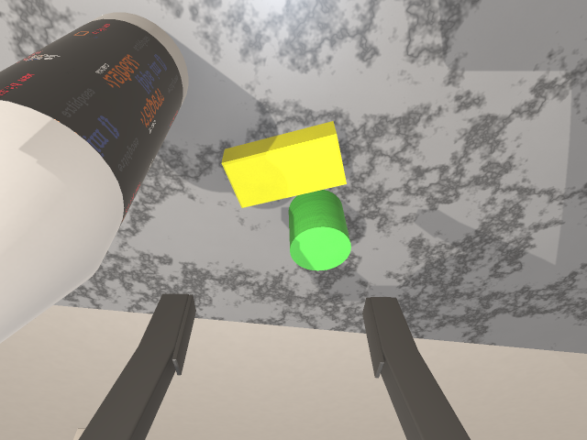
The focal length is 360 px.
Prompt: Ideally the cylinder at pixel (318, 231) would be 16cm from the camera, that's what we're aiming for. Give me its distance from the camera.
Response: 21cm

